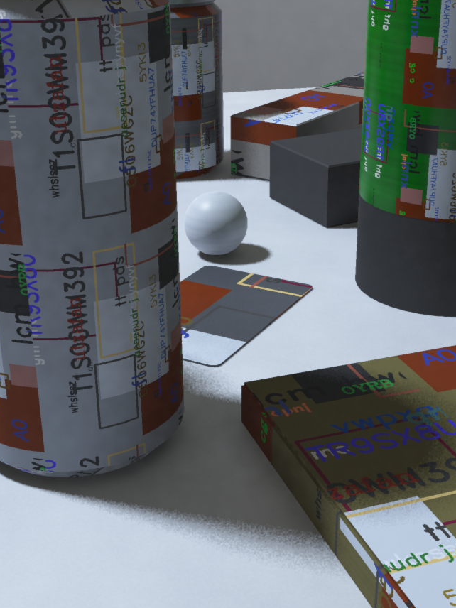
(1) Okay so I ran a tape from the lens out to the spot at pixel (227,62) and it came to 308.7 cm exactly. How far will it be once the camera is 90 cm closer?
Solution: That would be 218.7 cm.
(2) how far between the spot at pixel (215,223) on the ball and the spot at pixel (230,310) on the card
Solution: 5.8 cm
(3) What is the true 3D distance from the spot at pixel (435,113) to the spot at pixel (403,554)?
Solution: 18.7 cm
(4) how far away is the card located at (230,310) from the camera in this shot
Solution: 39.7 cm from the camera.
